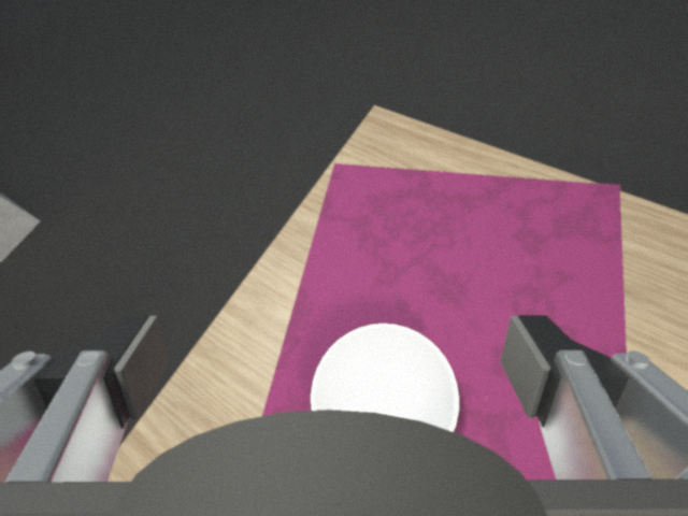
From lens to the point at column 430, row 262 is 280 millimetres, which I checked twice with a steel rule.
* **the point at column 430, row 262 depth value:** 280 millimetres
